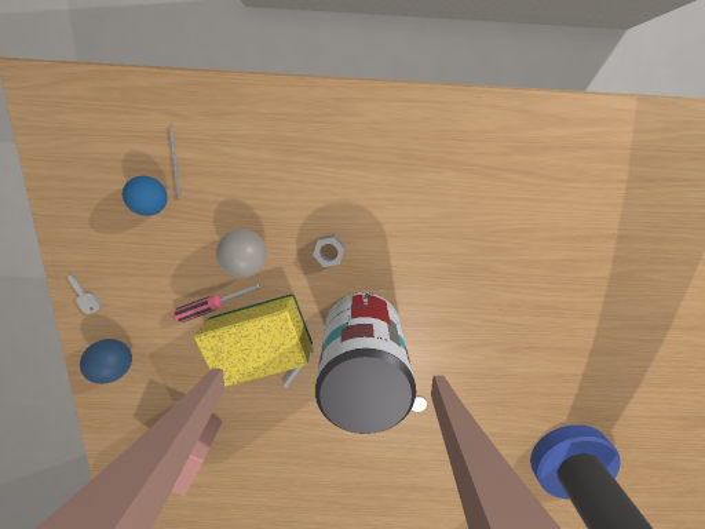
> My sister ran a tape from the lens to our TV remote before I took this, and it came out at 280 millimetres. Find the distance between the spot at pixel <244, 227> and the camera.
334 millimetres.
